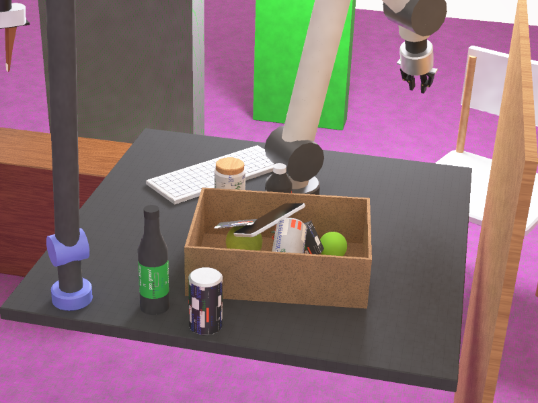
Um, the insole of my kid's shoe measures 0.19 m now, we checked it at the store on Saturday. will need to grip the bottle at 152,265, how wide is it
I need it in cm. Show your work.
Depth ≈ 187.6 cm
Opposite edges: (137, 260), (167, 259)
Size in the image = √((167 − 137)² + (260 − 259)²) = 30 px
Focal length ≈ 950 px
Actual size = depth × size in the image ÷ focal length = 187.6 × 30 ÷ 950 = 5.9 cm
